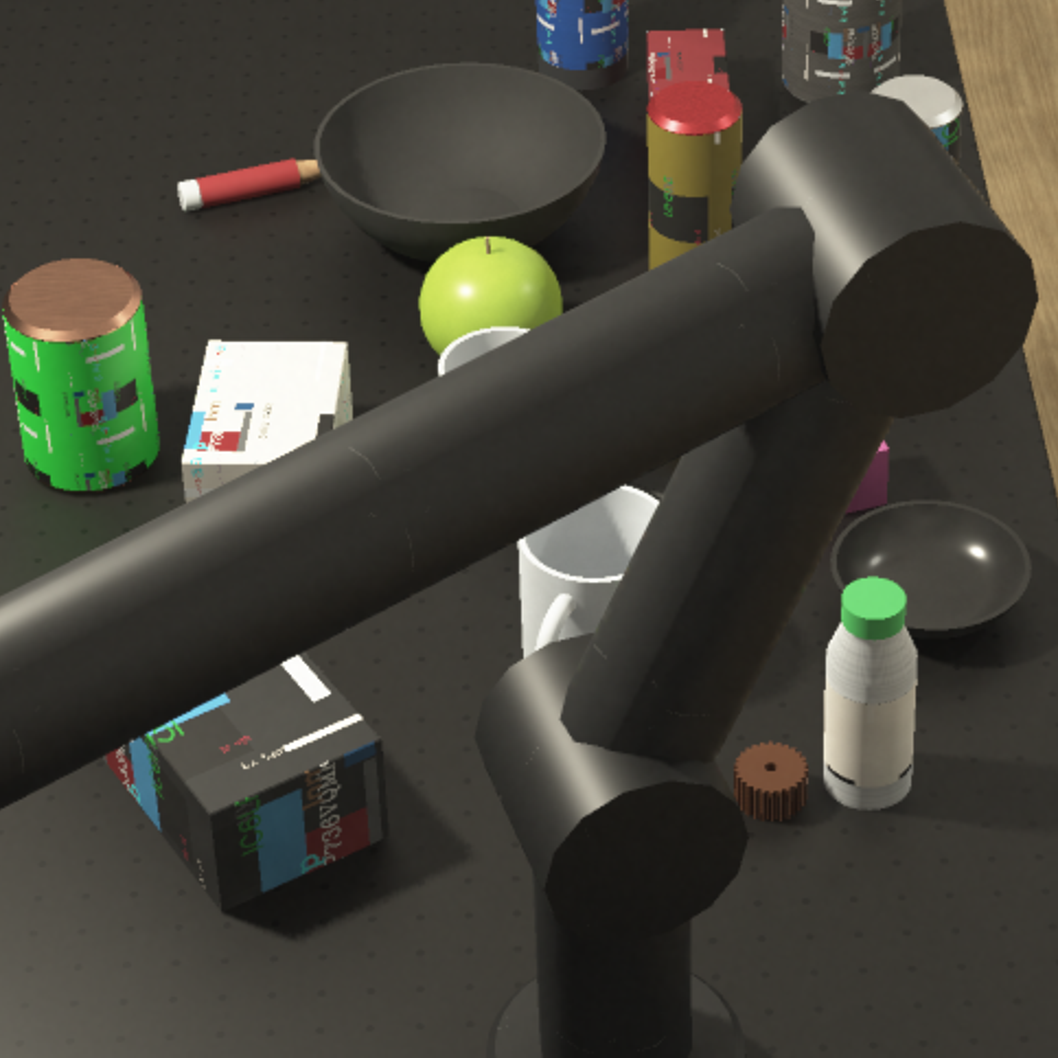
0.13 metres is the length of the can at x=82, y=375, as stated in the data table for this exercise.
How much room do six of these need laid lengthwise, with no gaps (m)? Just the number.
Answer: 0.78
